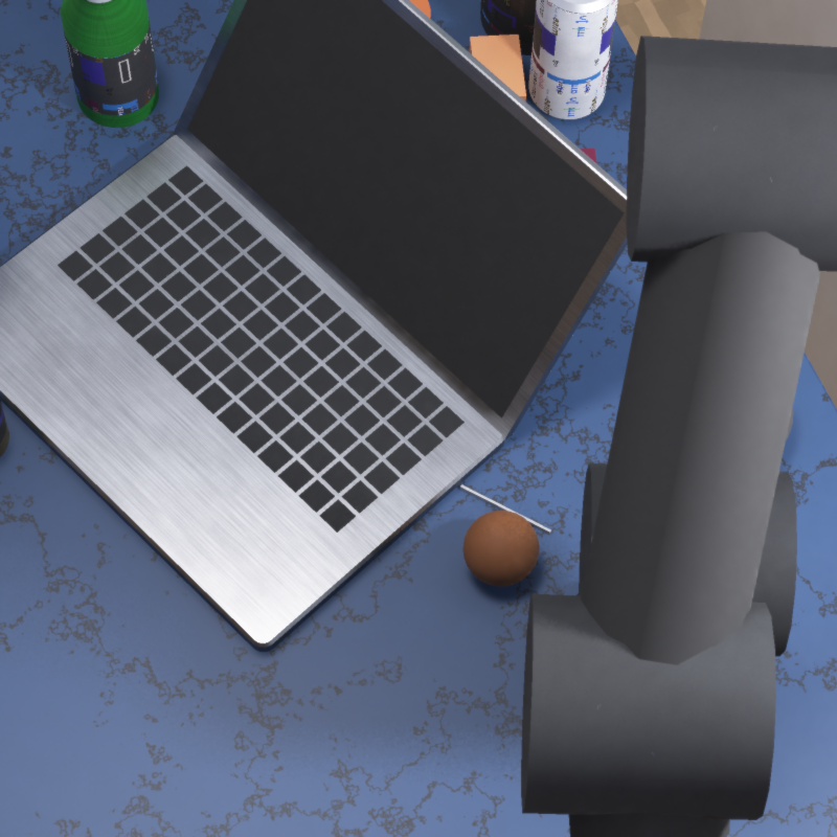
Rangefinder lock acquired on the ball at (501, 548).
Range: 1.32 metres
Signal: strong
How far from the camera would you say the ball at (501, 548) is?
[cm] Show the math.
Depth = 132.0 cm (as stated)
There's nothing to calculate: the depth is 132.0 cm.
